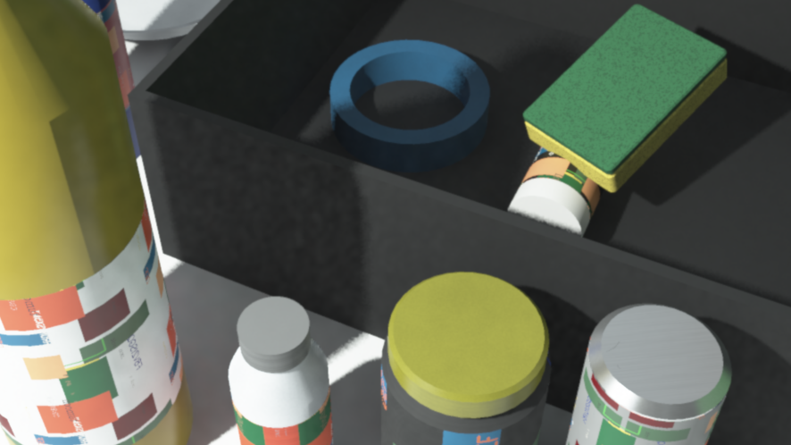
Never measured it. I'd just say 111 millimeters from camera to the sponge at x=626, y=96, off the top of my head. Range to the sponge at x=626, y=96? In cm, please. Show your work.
True size ≈ 10.2 cm
Edges: (564, 157), (688, 30)
Size in the image = √((688 - 564)² + (157 - 30)²) = 177 px
Focal length ≈ 1070 px
Distance = focal length × true size / size in the image = 1070 × 10.2 / 177 = 61.7 cm
